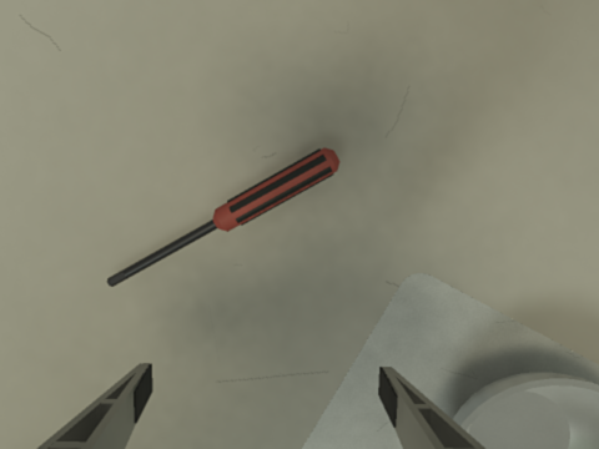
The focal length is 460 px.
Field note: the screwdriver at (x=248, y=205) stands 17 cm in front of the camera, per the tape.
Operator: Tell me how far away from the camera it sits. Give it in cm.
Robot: 17
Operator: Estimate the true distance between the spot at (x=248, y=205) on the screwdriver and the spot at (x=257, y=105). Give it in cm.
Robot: 3.9
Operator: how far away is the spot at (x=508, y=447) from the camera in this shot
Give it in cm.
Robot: 19
